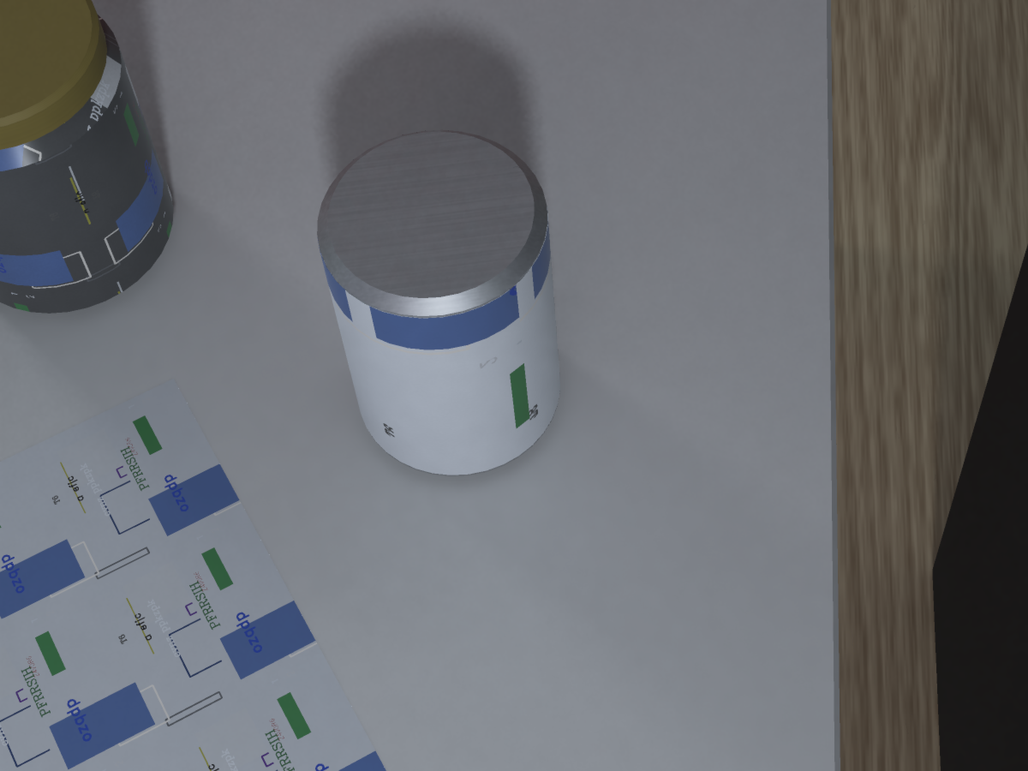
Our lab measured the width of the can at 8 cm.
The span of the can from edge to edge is 8 cm.
